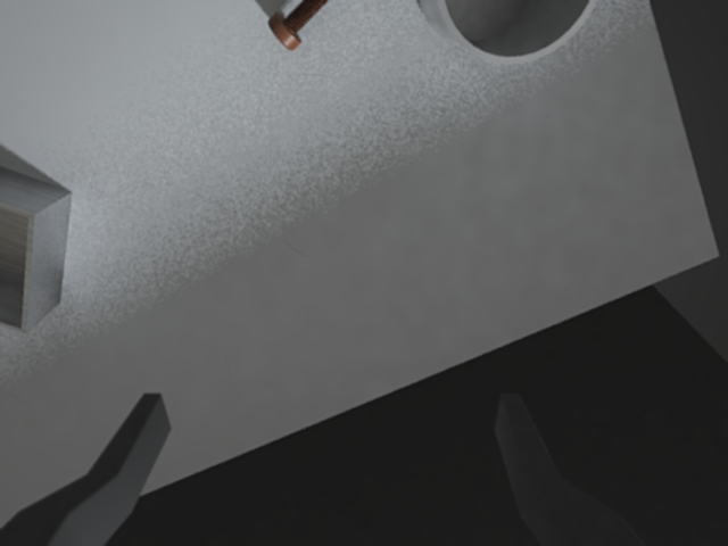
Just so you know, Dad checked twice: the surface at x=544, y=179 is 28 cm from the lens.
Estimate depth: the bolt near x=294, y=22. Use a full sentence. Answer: The z-distance from the camera to the bolt near x=294, y=22 is 23.4 cm.
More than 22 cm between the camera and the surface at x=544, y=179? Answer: yes
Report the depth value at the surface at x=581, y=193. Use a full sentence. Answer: Along the camera's viewing axis, the surface at x=581, y=193 is 28.4 cm out.
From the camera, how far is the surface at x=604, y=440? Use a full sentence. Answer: Along the camera's viewing axis, the surface at x=604, y=440 is 41.5 cm out.
